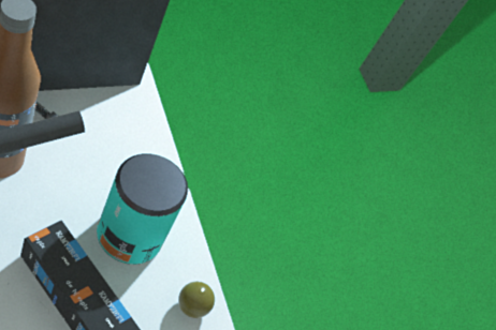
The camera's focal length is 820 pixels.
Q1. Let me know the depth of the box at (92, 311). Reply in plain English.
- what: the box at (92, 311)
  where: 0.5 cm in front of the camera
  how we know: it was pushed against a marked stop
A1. About 78.7 cm, going by the photo. Is 0.5 cm a typo?

